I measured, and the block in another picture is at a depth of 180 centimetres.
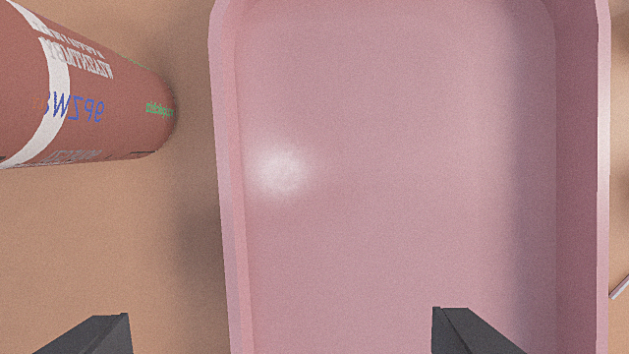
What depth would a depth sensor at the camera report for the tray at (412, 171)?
approximately 21.9 centimetres
